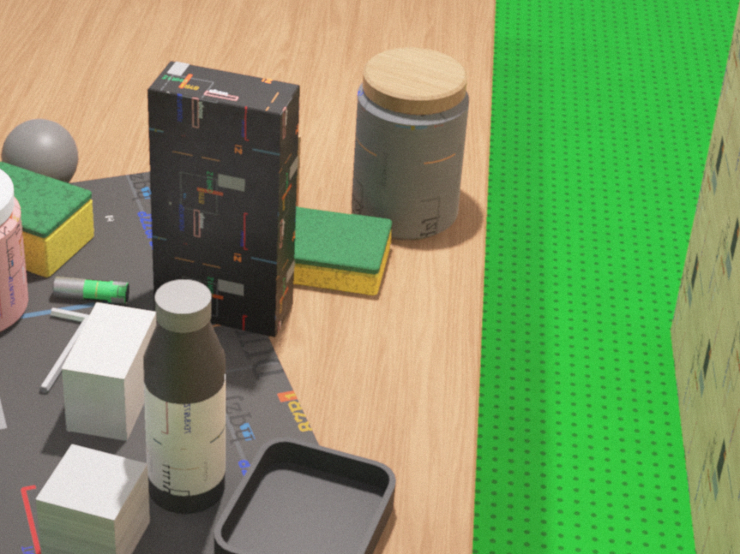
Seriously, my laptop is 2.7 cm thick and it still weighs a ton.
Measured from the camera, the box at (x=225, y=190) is 99 cm away.
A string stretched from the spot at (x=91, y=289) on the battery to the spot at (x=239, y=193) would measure 14 cm.
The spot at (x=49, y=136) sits 114 cm from the camera.
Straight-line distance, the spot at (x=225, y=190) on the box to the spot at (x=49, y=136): 21 cm.
